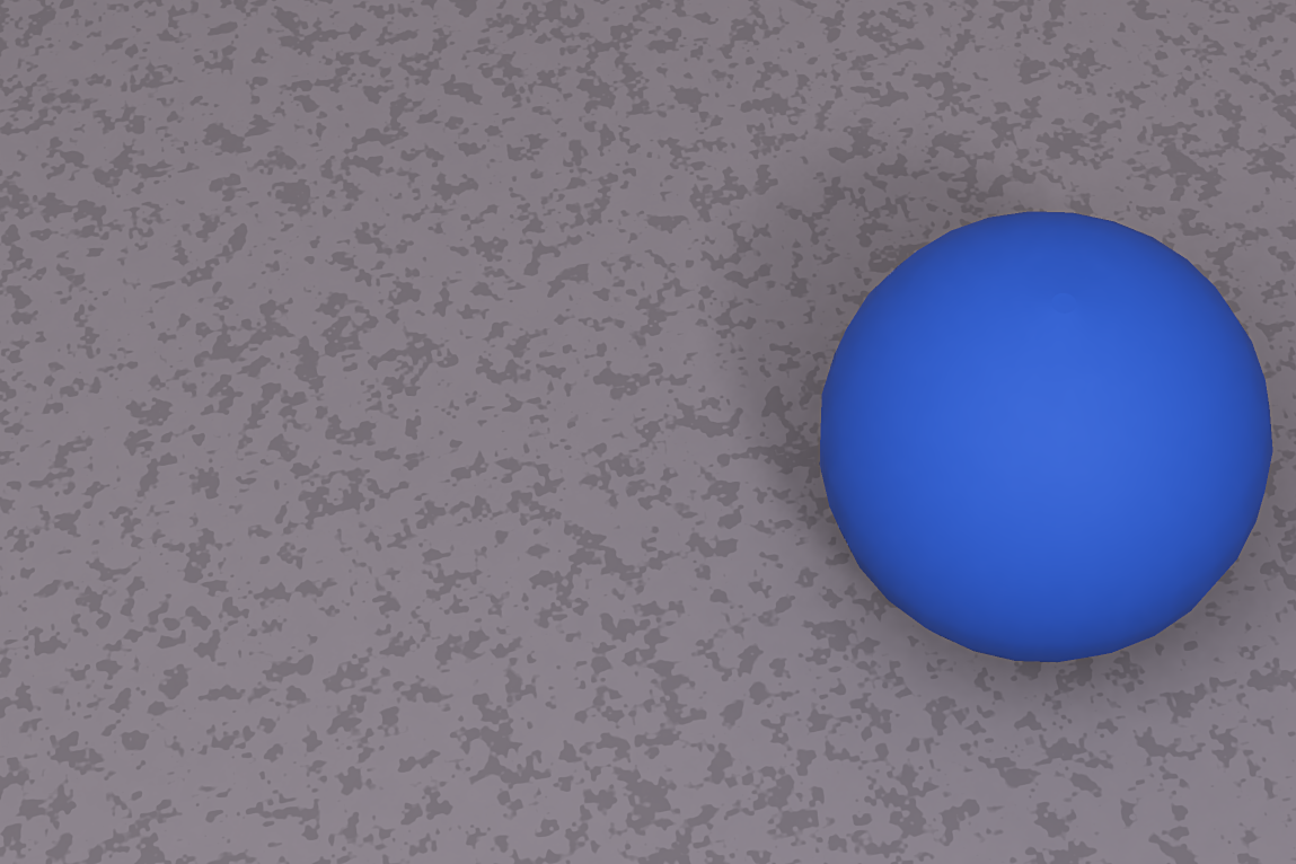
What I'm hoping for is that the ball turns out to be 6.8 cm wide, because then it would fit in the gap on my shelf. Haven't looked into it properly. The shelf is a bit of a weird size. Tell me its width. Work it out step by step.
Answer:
Depth ~ 33.0 cm
Edge pixels: (820, 436), (1271, 436)
Apparent span = 1271 - 820 = 451 px
Focal length ~ 2700 px
Physical span = depth * apparent span / focal length = 33.0 * 451 / 2700 = 5.5 cm
